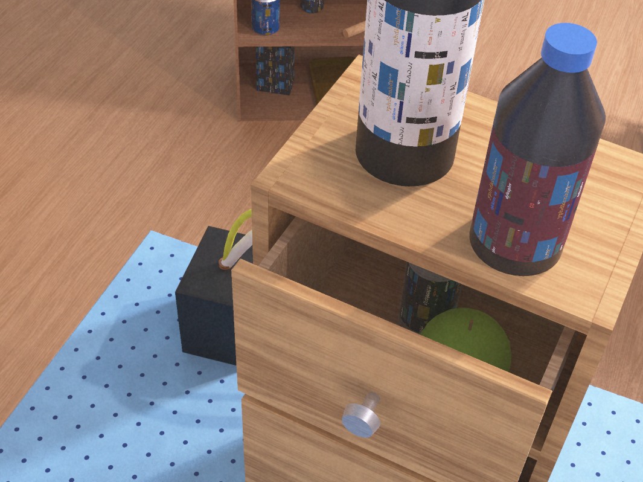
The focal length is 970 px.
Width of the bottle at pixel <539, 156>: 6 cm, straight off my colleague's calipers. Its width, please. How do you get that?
Physical size ~ 6.0 cm (given)
No estimate is needed, so the answer is 6.0 cm.
